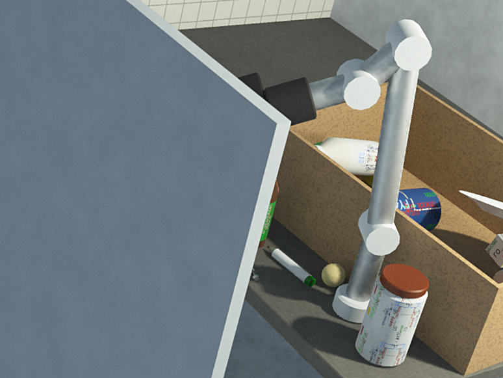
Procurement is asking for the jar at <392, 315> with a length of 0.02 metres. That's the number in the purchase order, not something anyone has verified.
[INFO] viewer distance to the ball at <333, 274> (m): 2.08
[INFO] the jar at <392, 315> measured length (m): 0.16
